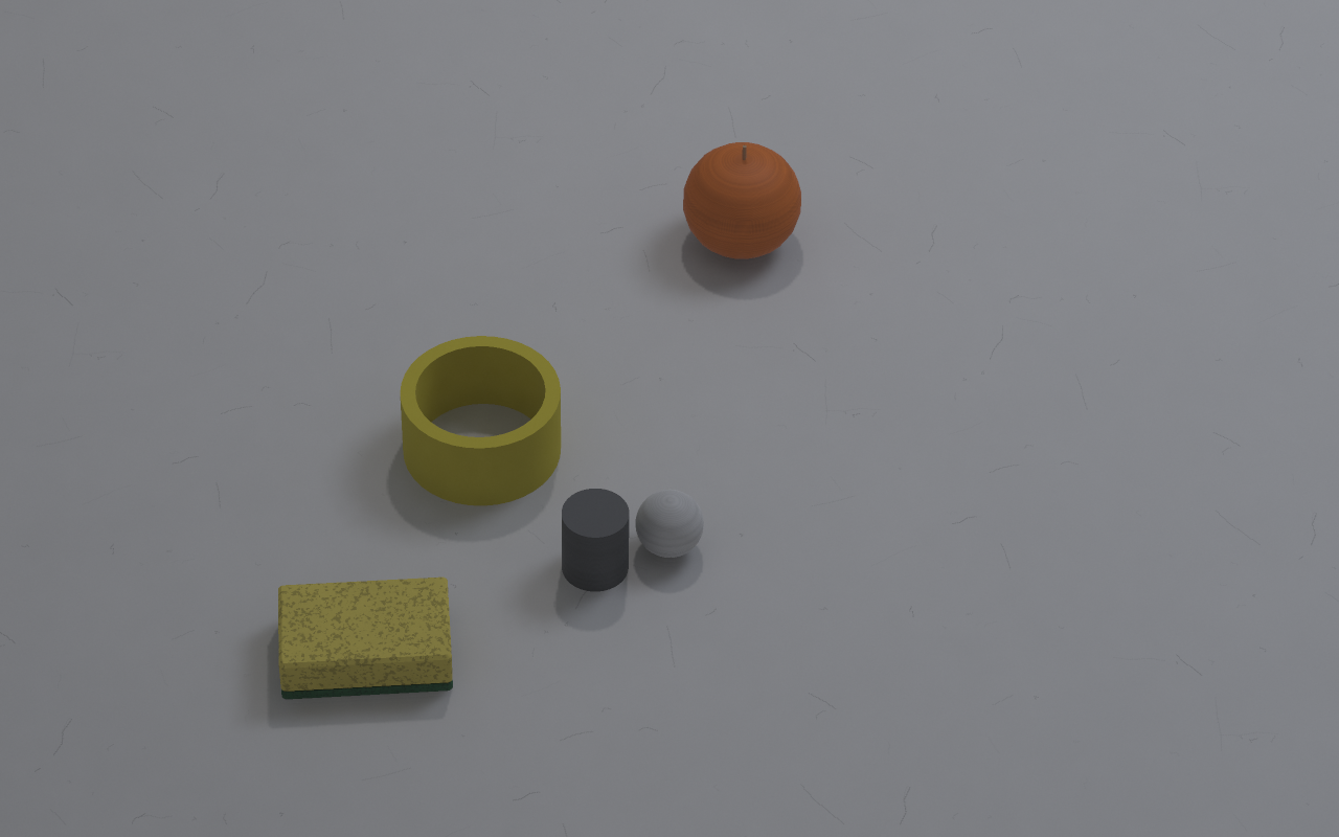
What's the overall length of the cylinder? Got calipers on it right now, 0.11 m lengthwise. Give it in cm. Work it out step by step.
Physical size ≈ 11.0 cm (as stated)
So the length is 11.0 cm.
